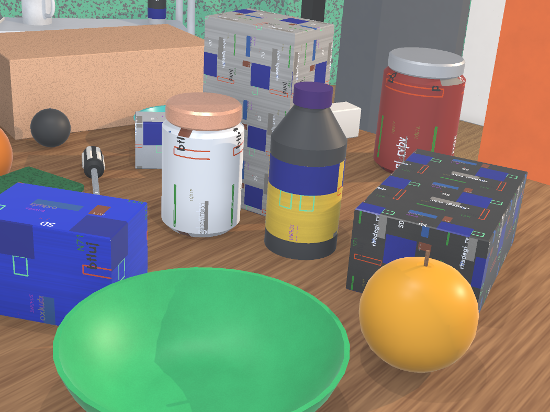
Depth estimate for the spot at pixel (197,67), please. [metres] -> Roughly 0.924 m
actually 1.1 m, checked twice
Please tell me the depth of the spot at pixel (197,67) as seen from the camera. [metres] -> 1.1 m
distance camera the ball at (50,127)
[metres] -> Roughly 0.949 m
